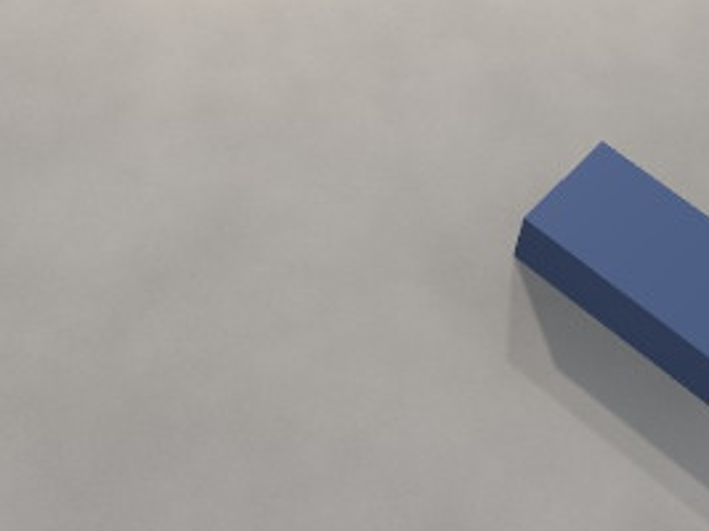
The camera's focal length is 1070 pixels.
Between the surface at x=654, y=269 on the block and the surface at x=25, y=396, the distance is 13.7 cm.
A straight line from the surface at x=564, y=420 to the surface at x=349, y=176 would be 8 cm long.
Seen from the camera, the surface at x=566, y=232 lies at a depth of 23.6 cm.
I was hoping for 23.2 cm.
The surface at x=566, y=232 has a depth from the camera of 23.6 cm.
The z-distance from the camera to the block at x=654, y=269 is 23.1 cm.
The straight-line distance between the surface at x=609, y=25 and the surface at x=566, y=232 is 8.4 cm.
